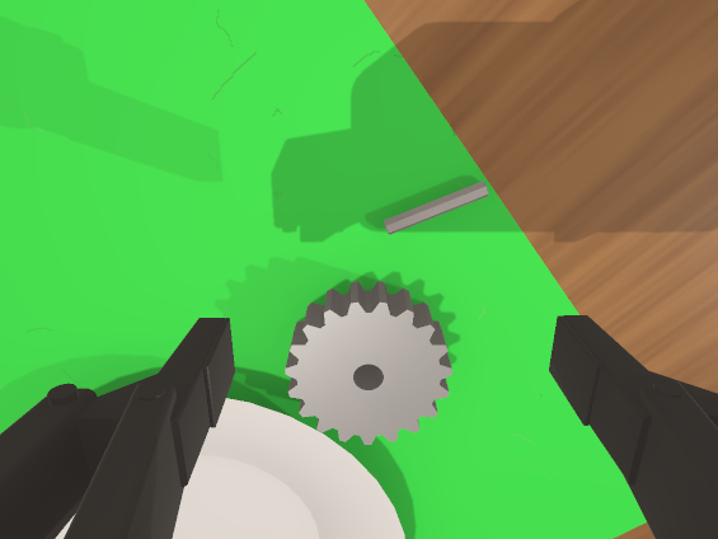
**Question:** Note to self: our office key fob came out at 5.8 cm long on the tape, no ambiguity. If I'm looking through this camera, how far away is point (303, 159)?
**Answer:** 17.1 cm

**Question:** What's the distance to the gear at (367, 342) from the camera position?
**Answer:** 17.5 cm

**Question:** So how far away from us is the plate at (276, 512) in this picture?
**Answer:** 21.8 cm

